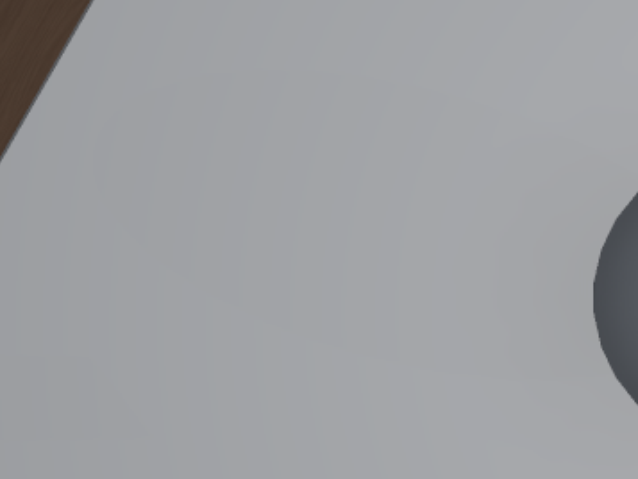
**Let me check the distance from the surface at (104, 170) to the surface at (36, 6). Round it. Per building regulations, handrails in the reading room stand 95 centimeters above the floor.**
roughly 100 centimeters

